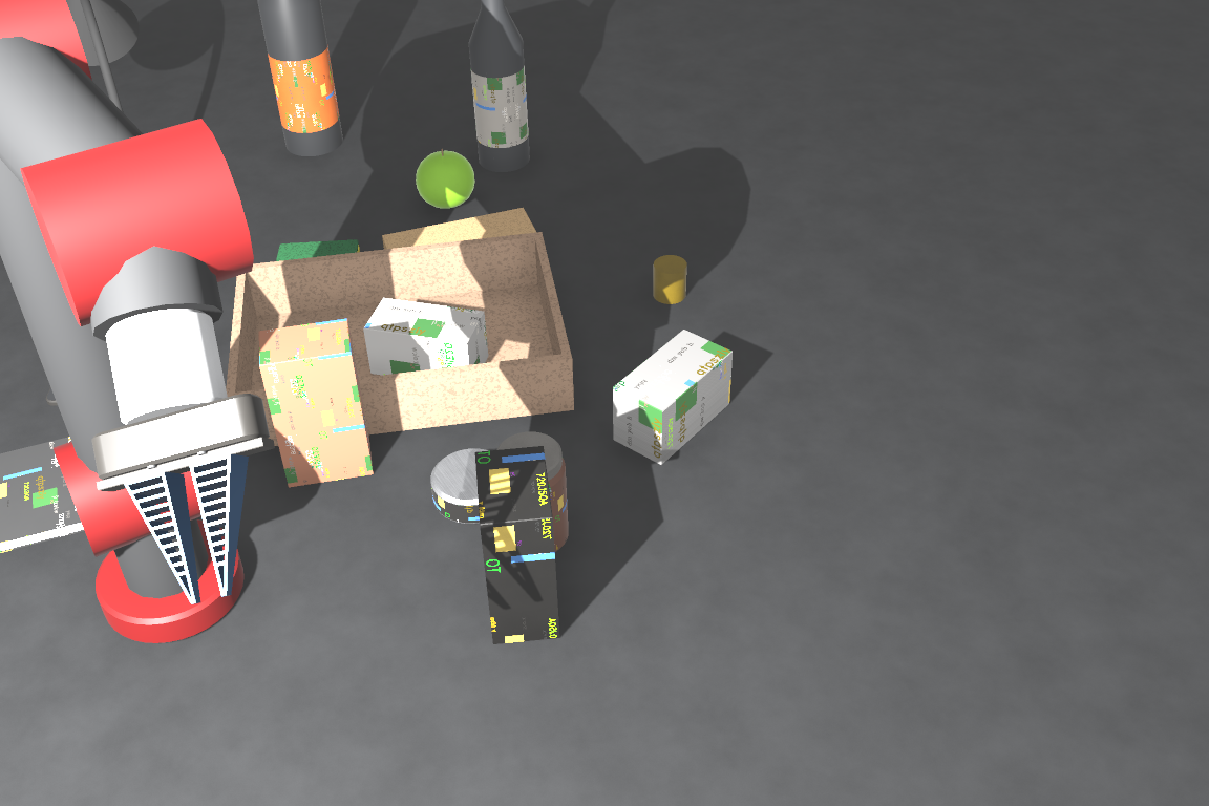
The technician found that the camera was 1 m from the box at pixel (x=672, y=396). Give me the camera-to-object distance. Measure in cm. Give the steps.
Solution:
Depth ≈ 100.0 cm, as given
No estimate is needed, so the answer is 100.0 cm.
